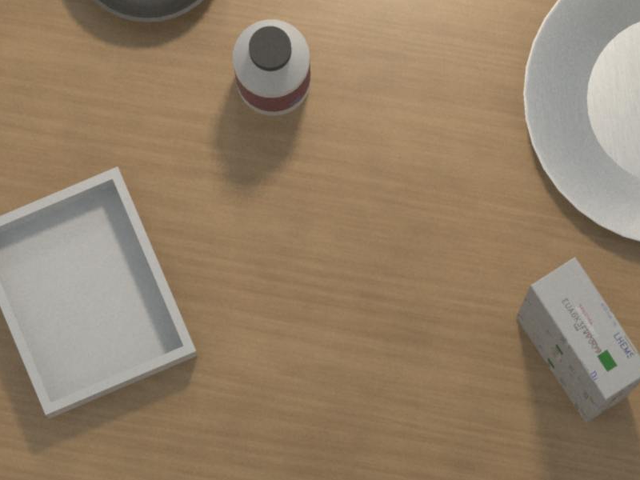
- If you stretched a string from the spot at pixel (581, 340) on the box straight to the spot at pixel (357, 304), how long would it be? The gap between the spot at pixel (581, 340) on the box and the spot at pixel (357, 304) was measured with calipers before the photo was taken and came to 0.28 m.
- It comes to 0.28 m.
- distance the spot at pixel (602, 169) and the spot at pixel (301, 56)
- 0.29 m
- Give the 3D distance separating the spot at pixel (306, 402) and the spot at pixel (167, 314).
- 0.14 m
